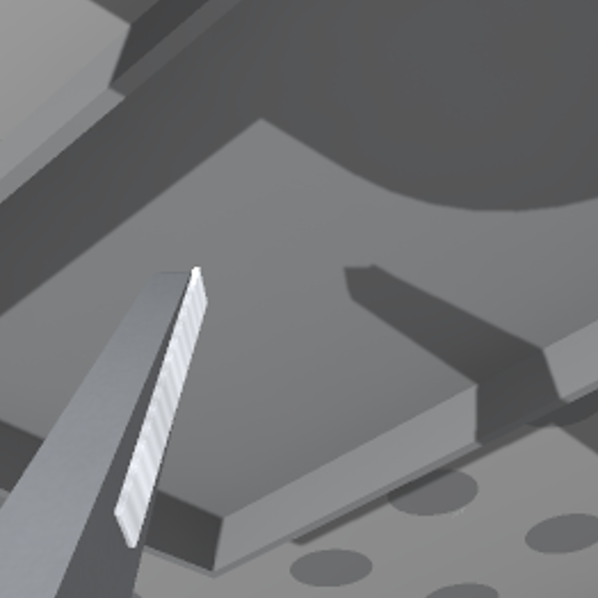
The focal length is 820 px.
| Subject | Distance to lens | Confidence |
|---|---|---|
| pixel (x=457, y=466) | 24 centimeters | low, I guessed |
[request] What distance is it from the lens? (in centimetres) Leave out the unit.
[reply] 20.1
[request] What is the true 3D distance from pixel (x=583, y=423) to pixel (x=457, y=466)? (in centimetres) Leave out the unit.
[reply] 3.2
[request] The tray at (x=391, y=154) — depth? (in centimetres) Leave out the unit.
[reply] 12.6
